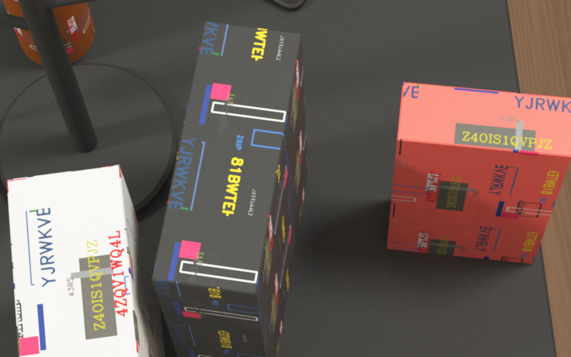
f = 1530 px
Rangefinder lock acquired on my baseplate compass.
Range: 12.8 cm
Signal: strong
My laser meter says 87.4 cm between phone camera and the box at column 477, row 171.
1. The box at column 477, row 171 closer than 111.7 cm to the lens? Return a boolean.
true
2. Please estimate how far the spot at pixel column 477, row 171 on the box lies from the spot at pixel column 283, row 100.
12.6 cm
